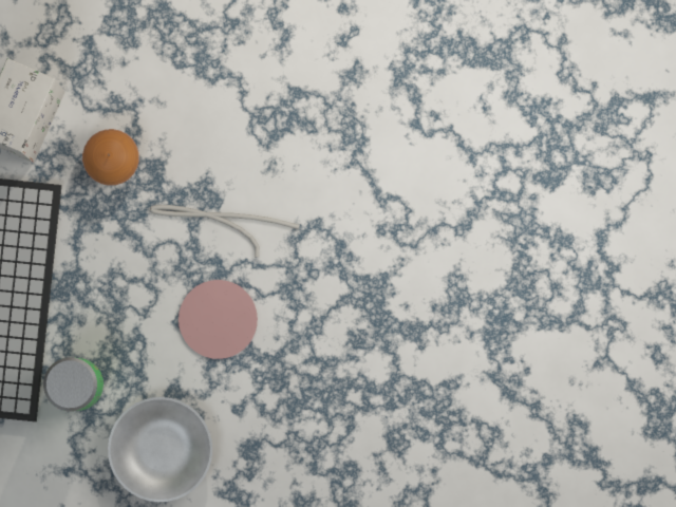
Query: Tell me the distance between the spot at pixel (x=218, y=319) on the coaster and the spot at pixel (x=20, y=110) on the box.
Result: ~1.2ft
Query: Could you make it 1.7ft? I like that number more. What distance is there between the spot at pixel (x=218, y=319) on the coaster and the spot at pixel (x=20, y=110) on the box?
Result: ~1.2ft
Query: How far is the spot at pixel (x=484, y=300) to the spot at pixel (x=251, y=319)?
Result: ~1ft
